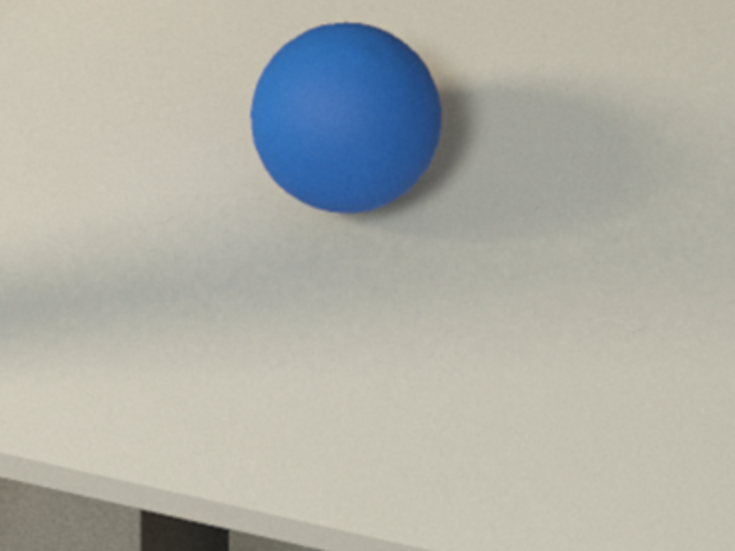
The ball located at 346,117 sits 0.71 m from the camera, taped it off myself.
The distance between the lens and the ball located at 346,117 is 0.71 m.
